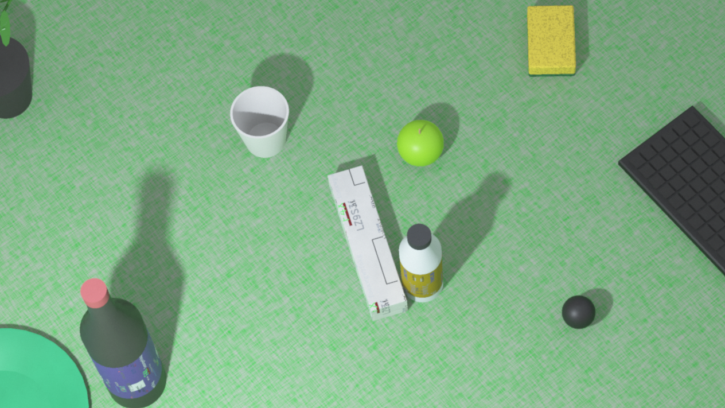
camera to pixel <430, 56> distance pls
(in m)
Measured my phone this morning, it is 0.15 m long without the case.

Roughly 2.62 m.

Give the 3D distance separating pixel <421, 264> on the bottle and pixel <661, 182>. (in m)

I get 0.36 m.

